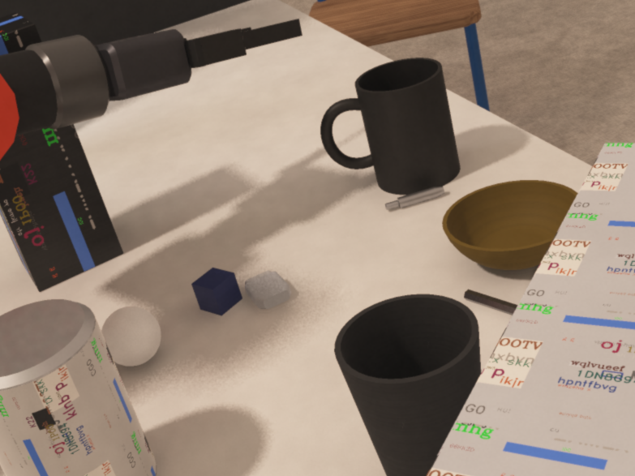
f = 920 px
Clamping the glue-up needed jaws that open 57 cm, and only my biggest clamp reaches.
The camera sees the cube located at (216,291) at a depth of 64.1 cm.
